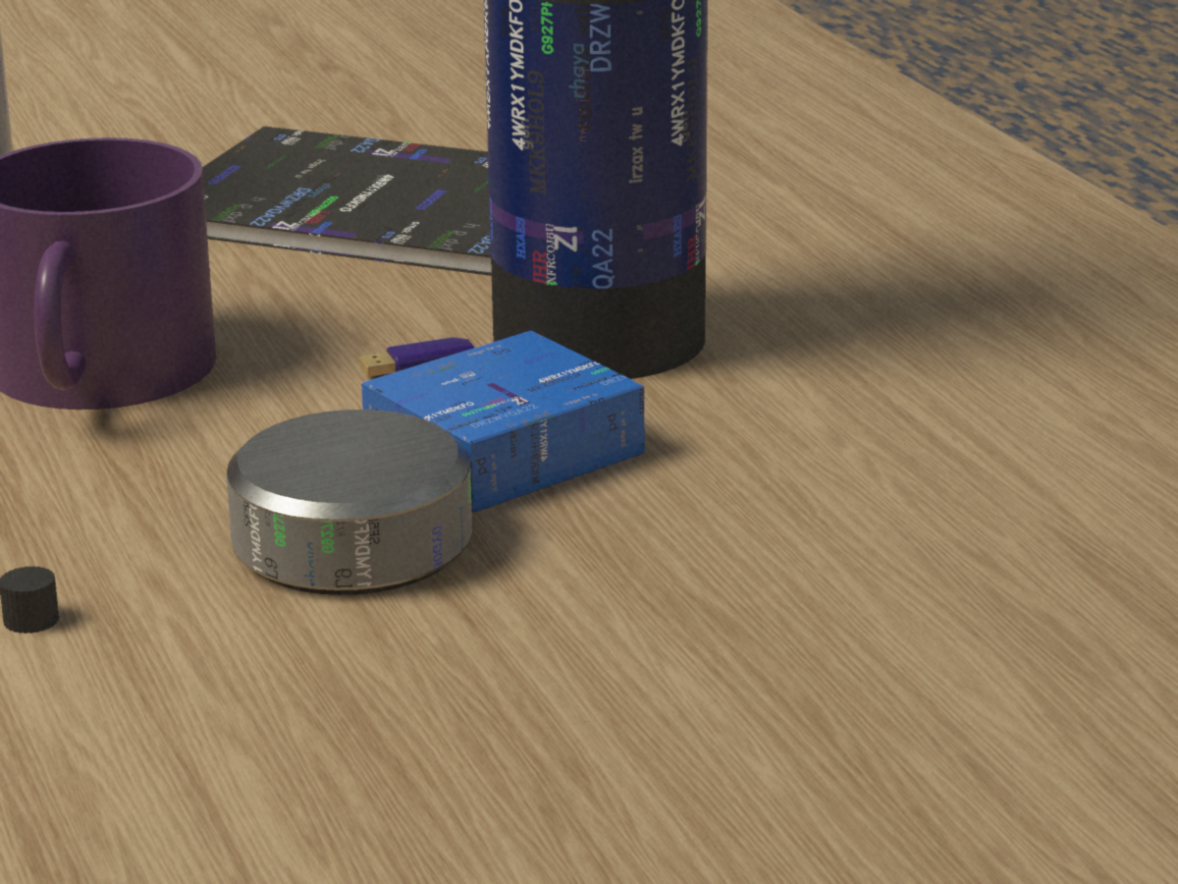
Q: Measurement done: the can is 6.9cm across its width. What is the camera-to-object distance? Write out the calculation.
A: Real size ~ 6.9 cm (from the question)
Edges: (229, 508), (470, 496)
Size in pixels = sqrt((470 - 229)**2 + (508 - 496)**2) = 241 px
Focal length ~ 2800 px
Distance = focal length * real size / size in pixels = 2800 * 6.9 / 241 = 80.2 cm
